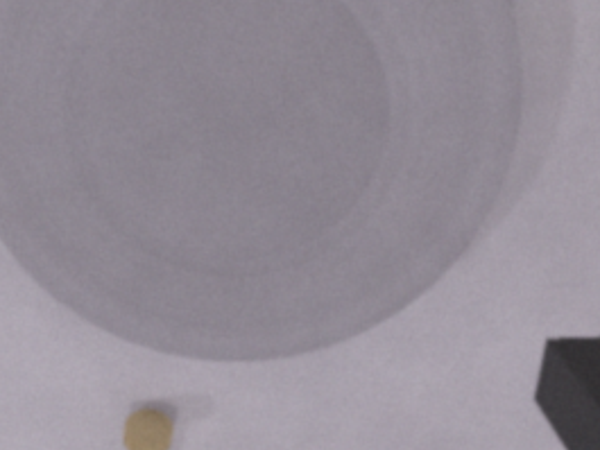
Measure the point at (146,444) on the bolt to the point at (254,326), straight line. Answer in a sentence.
From the point at (146,444) on the bolt to the point at (254,326) it is 79mm.
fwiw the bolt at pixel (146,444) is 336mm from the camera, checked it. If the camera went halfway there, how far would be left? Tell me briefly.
That would be 168mm.
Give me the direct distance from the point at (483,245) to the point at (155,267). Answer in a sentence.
Measured in 3D, the distance from the point at (483,245) to the point at (155,267) is 153mm.
